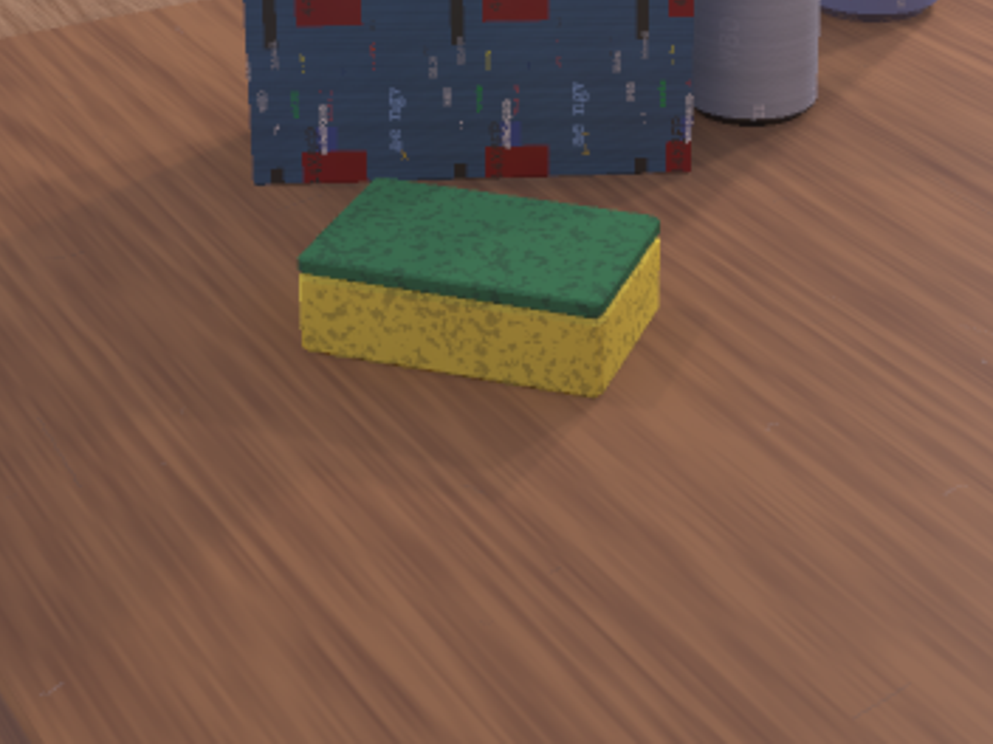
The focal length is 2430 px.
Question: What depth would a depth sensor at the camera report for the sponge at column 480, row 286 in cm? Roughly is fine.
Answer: About 75cm.

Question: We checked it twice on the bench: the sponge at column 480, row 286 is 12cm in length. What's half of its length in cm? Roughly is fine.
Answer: 6cm.

